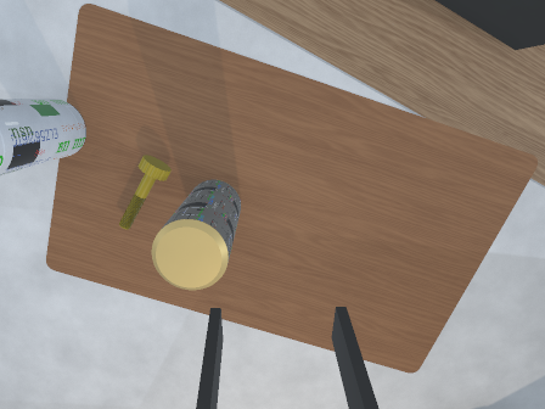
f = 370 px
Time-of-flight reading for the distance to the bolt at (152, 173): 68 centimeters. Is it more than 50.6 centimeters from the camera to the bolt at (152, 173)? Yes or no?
yes
